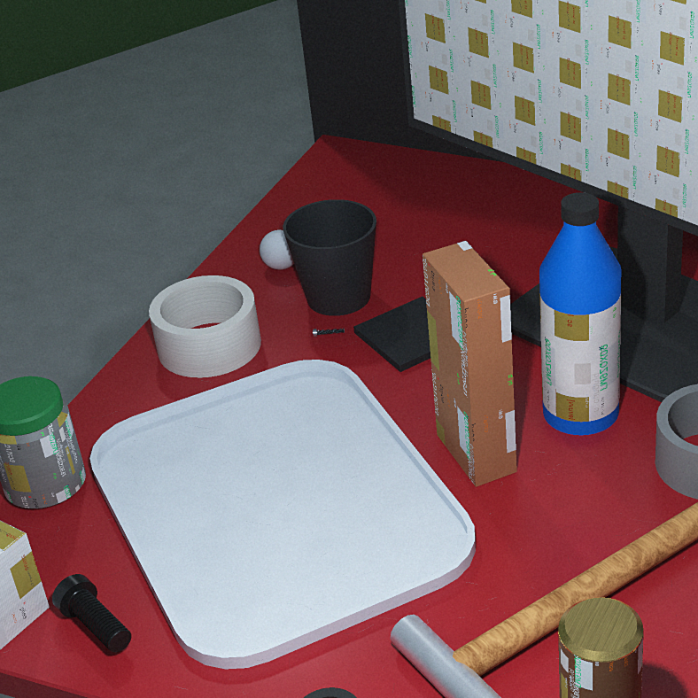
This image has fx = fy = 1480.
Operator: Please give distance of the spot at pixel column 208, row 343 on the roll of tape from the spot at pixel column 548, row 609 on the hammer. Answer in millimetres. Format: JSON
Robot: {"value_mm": 440}
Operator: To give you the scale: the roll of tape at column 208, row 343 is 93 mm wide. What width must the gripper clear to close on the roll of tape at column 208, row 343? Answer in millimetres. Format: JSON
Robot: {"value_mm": 93}
